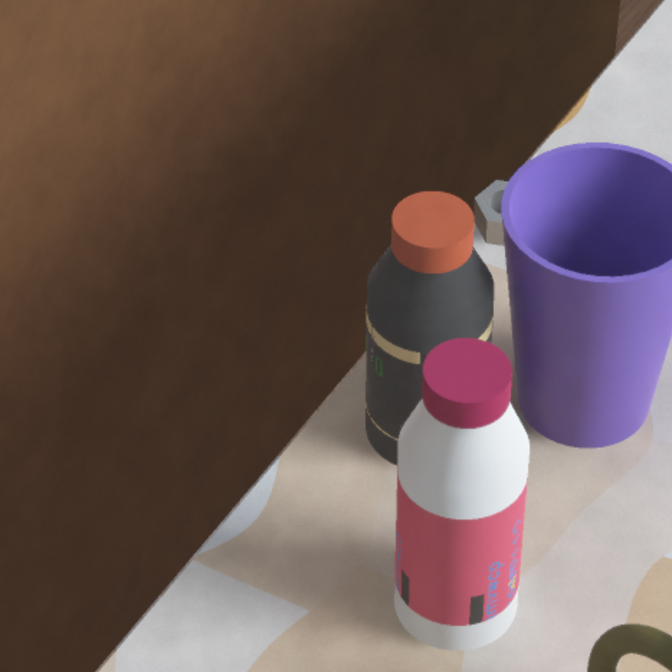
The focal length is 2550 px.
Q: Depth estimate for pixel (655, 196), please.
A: 96.8 cm
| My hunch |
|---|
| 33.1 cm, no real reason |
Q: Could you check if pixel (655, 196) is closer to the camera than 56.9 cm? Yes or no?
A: No
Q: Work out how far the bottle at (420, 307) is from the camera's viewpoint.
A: 93 cm
